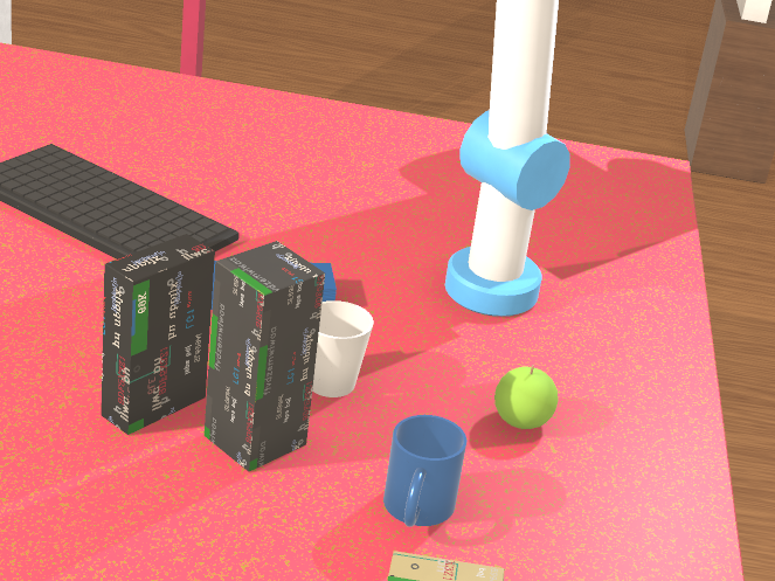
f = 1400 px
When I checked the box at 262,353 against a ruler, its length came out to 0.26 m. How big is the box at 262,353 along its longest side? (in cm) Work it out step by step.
Real span = 26.0 cm, as given
Answer: 26.0 cm
